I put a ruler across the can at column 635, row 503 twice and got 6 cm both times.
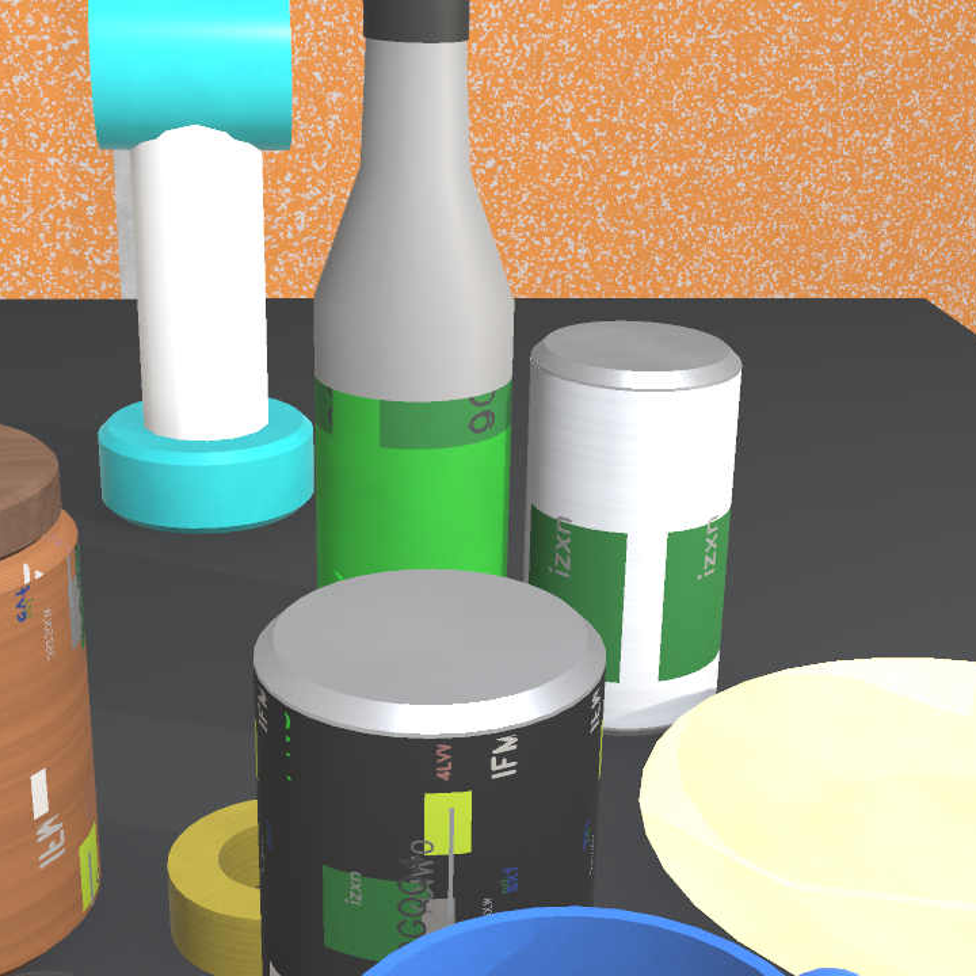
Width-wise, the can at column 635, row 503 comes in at 6 cm.
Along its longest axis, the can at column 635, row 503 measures 12 cm.
